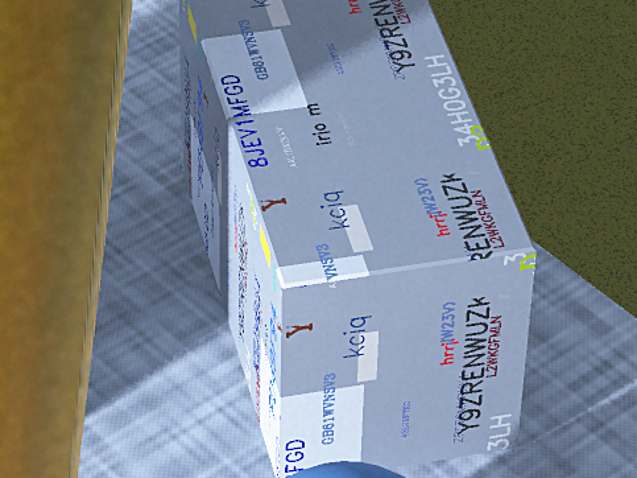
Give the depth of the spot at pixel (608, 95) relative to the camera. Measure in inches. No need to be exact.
roughly 76 in
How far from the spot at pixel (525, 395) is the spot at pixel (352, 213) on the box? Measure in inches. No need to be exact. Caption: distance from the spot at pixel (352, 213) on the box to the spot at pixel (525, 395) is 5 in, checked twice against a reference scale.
5 in
